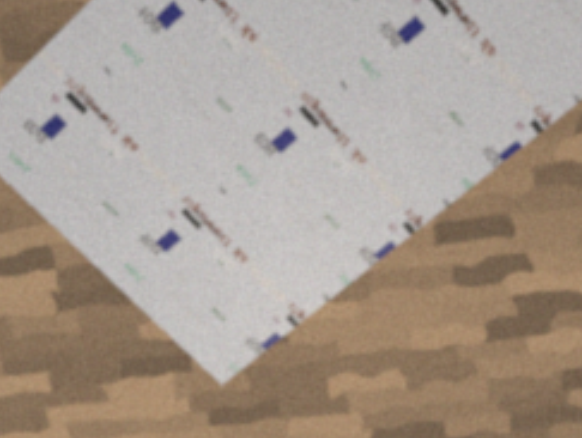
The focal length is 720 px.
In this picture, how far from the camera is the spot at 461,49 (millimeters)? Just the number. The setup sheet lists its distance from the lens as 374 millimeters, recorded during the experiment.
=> 374
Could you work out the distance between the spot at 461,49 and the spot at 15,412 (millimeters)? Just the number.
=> 343
